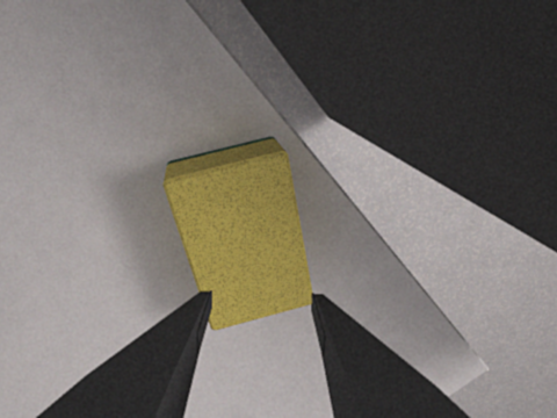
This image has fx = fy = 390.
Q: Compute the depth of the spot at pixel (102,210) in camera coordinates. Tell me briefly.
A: 24.6cm, roughly.
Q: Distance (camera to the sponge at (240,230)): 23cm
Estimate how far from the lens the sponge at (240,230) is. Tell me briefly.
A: According to the information above, 23cm.
